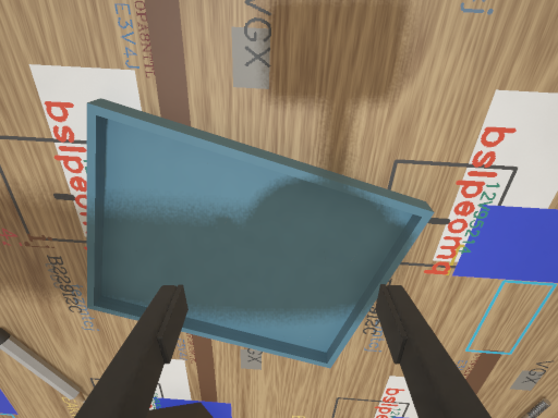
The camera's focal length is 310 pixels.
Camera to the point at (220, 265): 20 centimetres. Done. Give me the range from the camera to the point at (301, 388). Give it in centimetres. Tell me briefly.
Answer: The point at (301, 388) has a depth from the camera of 26.8 centimetres.
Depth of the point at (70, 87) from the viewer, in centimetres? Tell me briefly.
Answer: The camera sees the point at (70, 87) at a depth of 15.3 centimetres.
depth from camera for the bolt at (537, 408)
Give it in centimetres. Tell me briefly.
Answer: The depth of the bolt at (537, 408) is 25.5 centimetres.
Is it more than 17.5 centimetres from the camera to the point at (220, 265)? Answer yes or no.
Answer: yes
